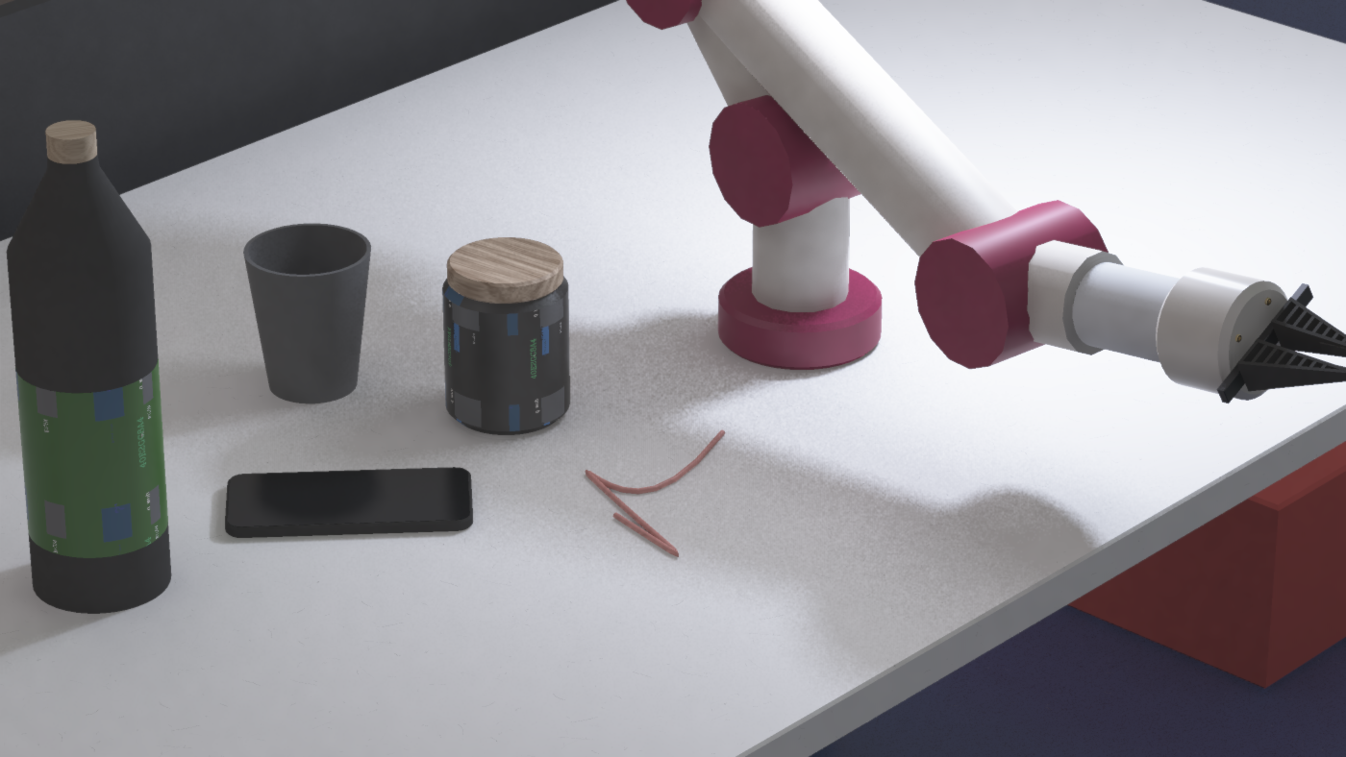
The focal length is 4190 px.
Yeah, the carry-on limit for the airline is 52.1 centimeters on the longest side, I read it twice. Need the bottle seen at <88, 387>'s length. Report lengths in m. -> 0.32 m end to end.
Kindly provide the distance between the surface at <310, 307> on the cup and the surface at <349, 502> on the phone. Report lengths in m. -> I'd say 0.17 m.
